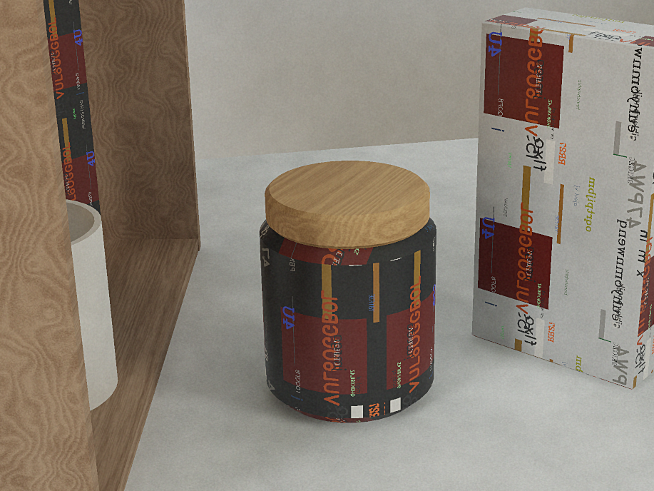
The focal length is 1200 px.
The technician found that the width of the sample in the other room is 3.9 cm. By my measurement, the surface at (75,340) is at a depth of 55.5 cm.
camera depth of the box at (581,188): 73.2 cm
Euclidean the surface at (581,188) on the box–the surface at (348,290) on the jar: 16.3 cm
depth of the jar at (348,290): 68.2 cm
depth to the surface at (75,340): 55.5 cm
